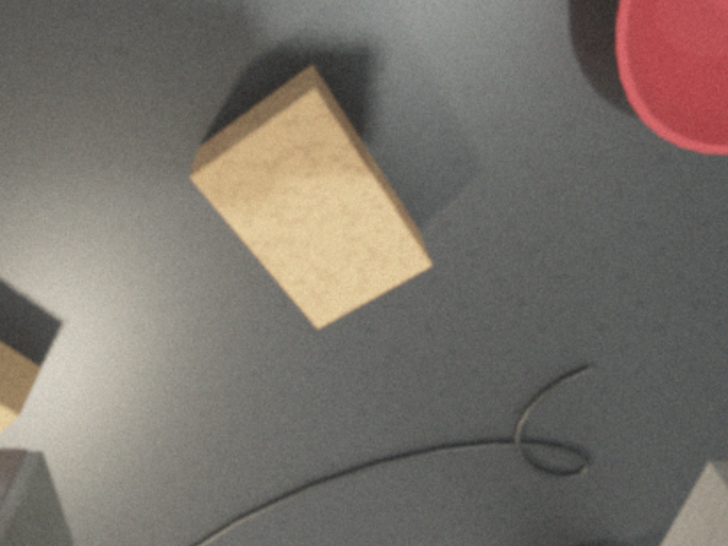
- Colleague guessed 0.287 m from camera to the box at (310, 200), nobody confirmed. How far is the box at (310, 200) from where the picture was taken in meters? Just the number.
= 0.244
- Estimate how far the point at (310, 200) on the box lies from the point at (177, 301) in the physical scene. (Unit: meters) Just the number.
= 0.099
